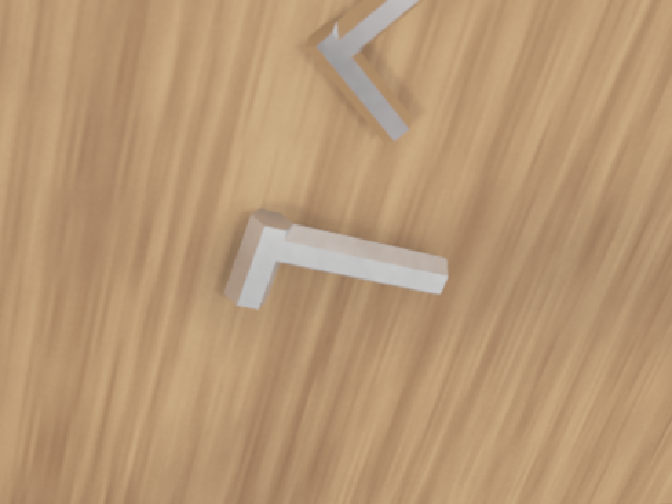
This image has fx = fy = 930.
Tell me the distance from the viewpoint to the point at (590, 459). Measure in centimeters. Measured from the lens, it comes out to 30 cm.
30 cm

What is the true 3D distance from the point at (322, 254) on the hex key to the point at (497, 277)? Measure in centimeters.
Roughly 5.5 cm

